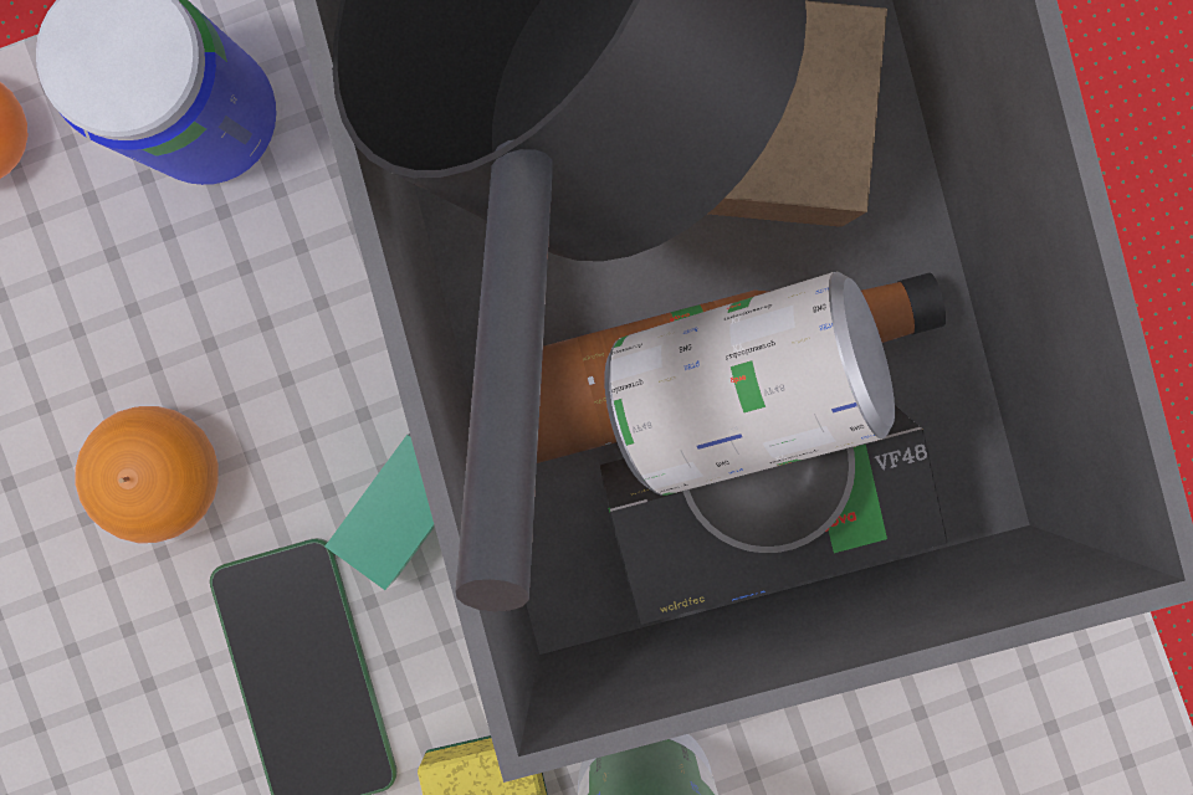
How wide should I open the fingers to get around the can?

7 centimetres

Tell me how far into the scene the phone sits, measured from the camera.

81 centimetres

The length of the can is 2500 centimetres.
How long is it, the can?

About 12 centimetres, going by the photo. Is 2500 centimetres a typo?

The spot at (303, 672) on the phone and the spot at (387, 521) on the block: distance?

11 centimetres

